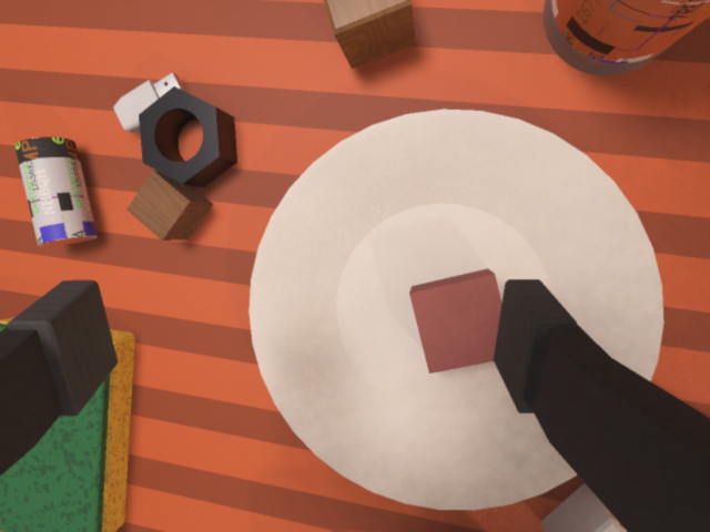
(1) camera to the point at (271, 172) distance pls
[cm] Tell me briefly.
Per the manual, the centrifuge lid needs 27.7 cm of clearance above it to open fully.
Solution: About 22.5 cm.
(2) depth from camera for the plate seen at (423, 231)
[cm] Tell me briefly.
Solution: The depth is 21.1 cm.
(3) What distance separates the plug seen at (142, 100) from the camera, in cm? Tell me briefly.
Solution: The depth is 22.3 cm.
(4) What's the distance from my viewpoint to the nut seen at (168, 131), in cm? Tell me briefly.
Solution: The nut seen at (168, 131) sits about 22.2 cm away.
